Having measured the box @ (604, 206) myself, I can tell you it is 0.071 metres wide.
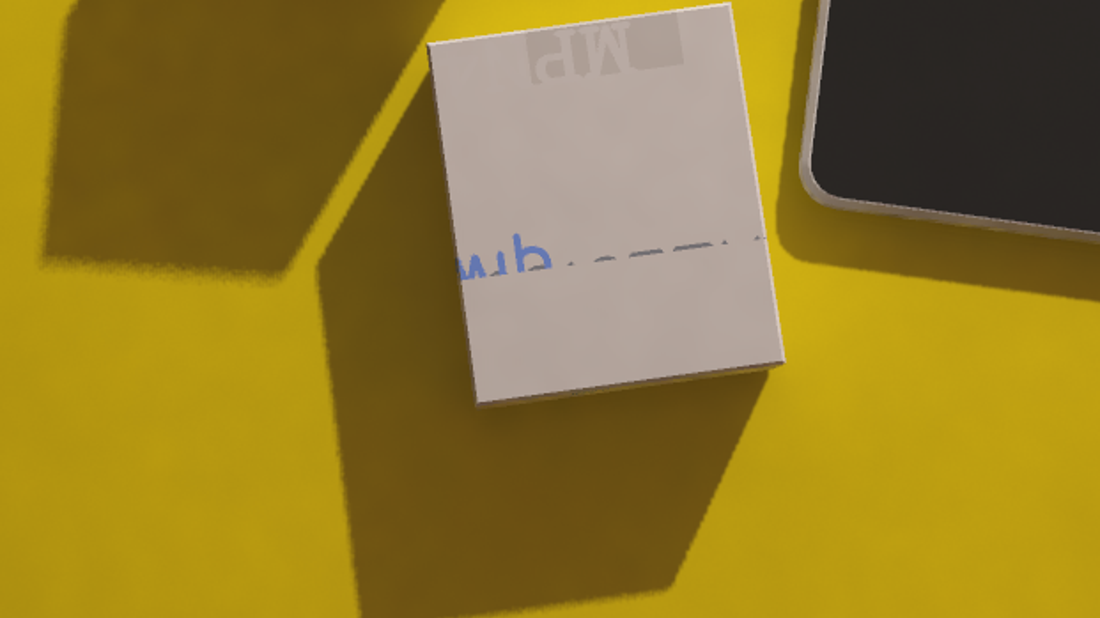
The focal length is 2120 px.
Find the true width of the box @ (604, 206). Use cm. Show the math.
Real size = 7.1 cm (given)
So the width is 7.1 cm.
